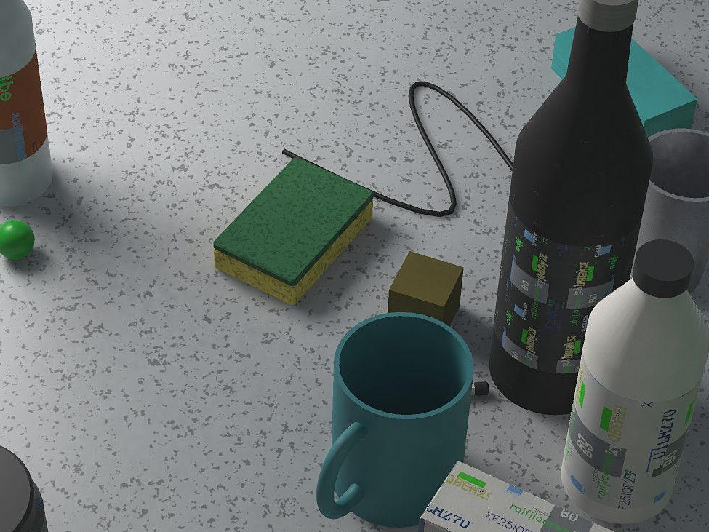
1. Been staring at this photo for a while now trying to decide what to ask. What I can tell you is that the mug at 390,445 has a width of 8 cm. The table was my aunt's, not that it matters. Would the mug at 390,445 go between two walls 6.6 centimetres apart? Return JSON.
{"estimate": false}
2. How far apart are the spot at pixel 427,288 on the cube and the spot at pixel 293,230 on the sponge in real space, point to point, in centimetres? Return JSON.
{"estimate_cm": 11.1}
